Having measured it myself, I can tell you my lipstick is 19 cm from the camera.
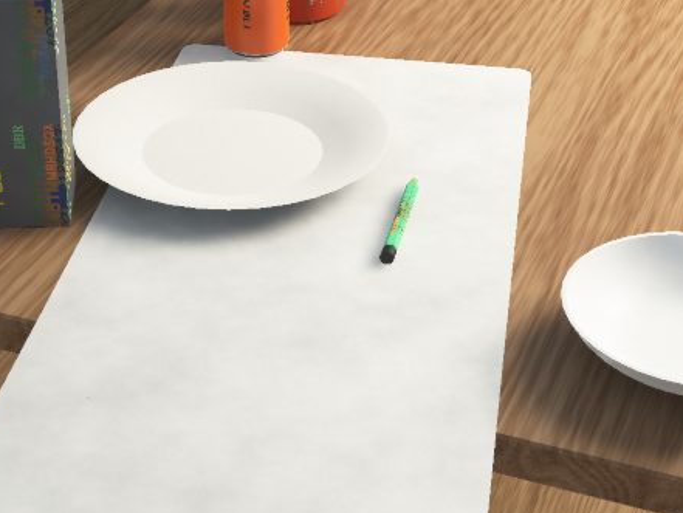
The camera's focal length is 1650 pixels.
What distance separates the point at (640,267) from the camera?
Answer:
105 cm
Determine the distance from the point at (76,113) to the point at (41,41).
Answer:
21.8 cm
